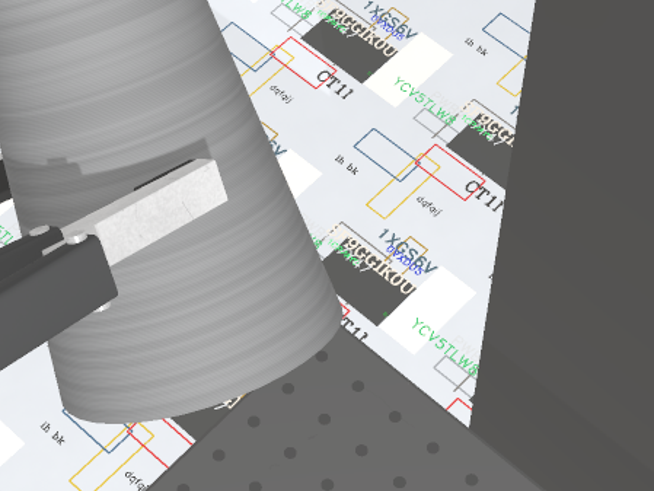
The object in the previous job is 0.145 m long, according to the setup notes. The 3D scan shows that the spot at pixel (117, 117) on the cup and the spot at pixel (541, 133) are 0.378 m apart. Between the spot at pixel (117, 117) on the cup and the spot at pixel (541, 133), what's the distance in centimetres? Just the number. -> 37.8
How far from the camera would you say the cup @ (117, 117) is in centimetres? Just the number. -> 43.4
